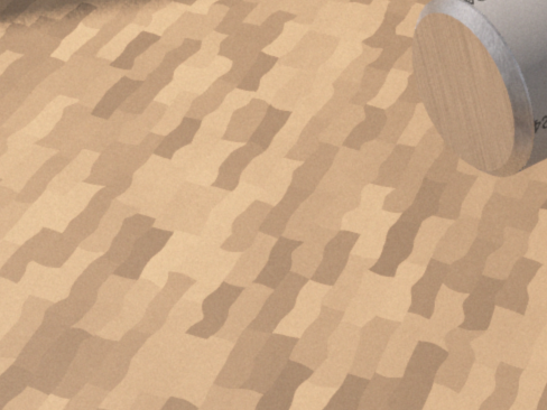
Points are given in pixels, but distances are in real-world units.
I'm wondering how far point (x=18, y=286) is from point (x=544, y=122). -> 18.8 inches
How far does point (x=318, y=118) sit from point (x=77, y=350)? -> 11.1 inches
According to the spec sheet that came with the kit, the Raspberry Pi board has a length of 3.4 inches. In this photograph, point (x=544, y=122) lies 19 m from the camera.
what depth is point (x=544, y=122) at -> 19 m can't be right. It looks like about 19.2 inches.
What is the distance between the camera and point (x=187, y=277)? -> 35.6 inches
